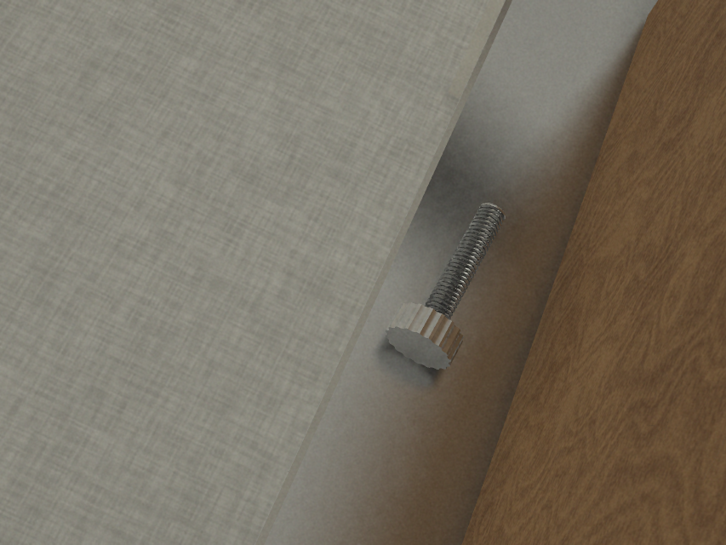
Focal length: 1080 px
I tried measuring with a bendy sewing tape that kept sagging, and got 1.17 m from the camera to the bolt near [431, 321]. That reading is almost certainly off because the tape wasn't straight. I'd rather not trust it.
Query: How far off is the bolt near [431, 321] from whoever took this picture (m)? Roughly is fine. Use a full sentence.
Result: Relative to the camera, the bolt near [431, 321] sits at a depth of 0.27 m.
